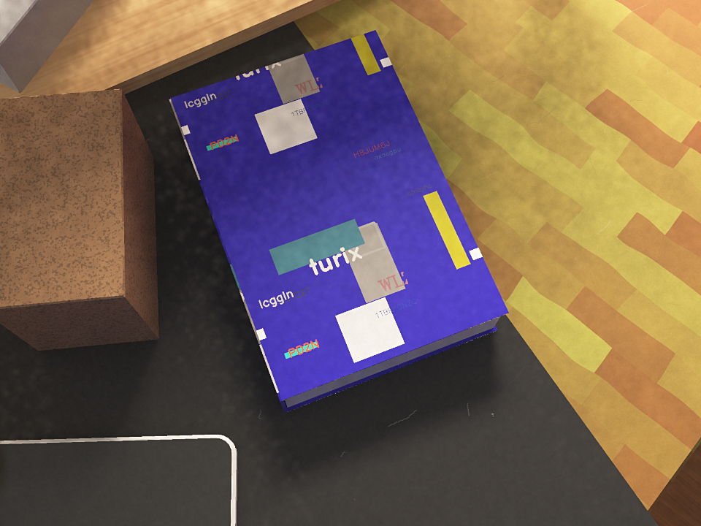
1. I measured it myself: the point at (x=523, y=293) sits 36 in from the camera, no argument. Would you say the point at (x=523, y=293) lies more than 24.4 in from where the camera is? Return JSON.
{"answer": true}
